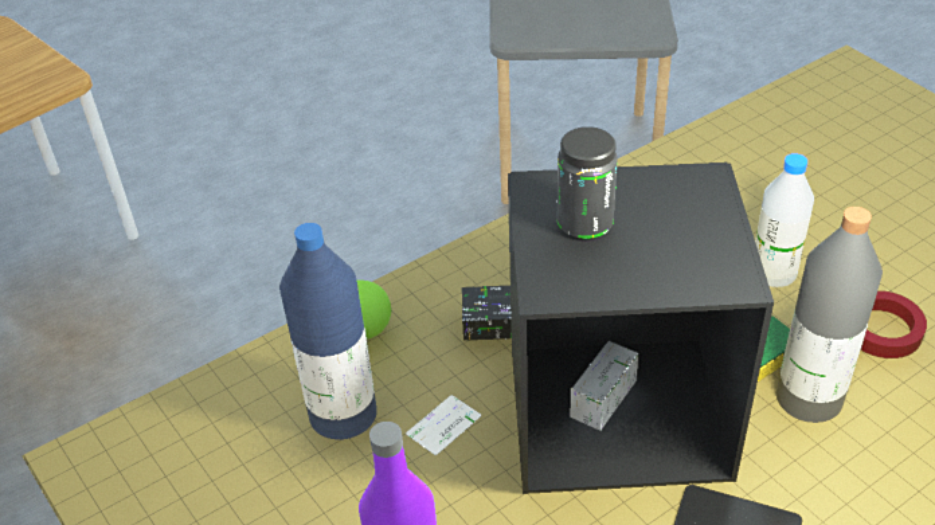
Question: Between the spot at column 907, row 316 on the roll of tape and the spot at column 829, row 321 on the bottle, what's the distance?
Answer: Approximately 0.3 m

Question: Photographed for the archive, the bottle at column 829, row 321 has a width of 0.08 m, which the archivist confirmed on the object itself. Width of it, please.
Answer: 0.08 m

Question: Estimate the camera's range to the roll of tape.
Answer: Approximately 1.49 m

